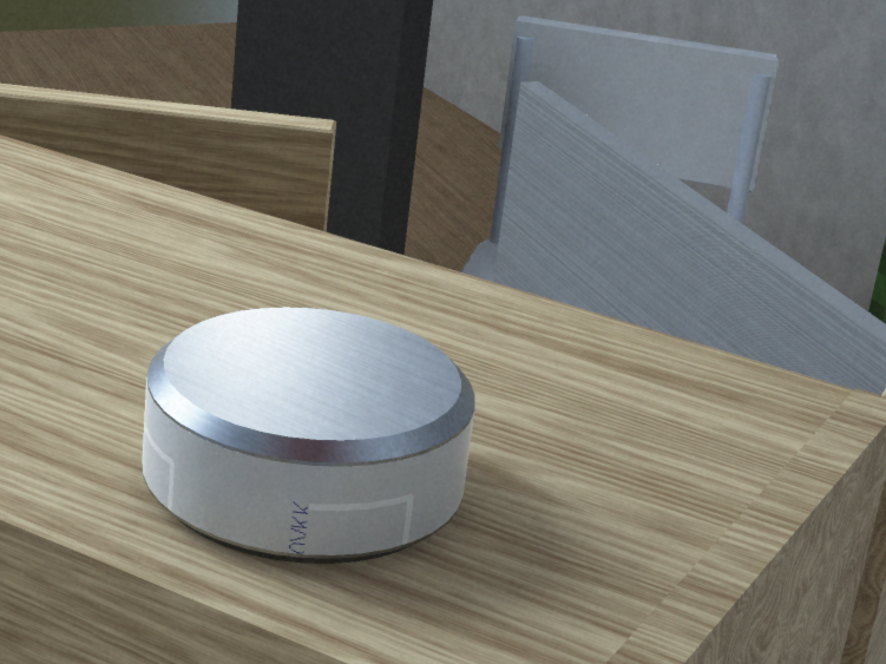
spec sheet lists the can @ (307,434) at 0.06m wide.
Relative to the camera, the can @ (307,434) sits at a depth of 0.36m.
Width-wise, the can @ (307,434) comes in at 0.06m.
